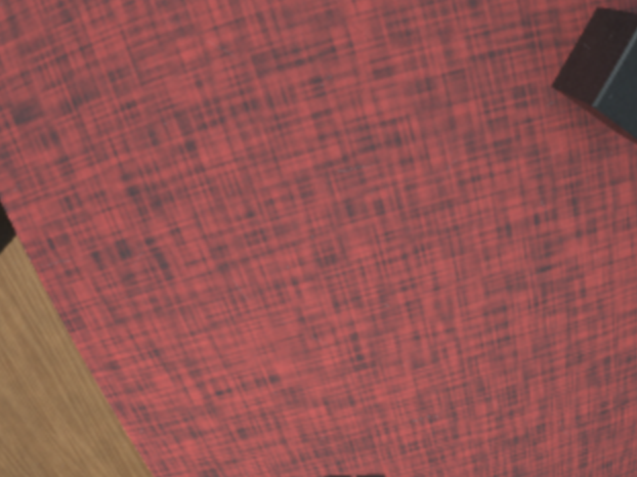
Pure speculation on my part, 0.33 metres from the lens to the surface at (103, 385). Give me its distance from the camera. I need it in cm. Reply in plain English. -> The camera is 33.3cm from the surface at (103, 385).
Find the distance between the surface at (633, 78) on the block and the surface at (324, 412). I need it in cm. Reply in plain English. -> approx 24.2cm
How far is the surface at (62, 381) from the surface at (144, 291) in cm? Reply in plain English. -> Looks like 125cm.
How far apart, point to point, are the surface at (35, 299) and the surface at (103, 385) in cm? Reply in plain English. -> approx 109.7cm
